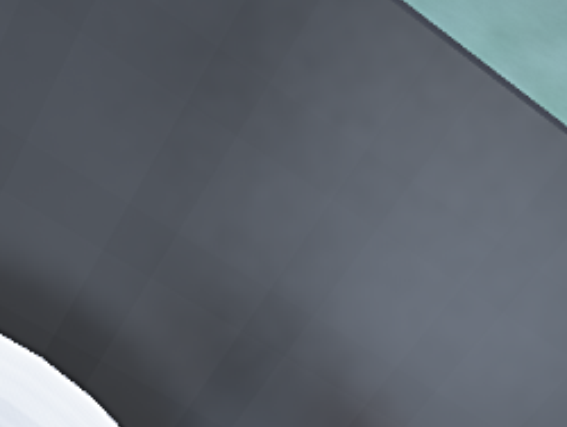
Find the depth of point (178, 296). It's roughly 0.139 meters from the lens.
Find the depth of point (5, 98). It's about 0.127 meters away.
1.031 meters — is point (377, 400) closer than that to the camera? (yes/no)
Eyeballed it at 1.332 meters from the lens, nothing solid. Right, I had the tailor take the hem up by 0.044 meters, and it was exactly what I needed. Yes.
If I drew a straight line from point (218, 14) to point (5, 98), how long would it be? The distance is about 0.051 meters.
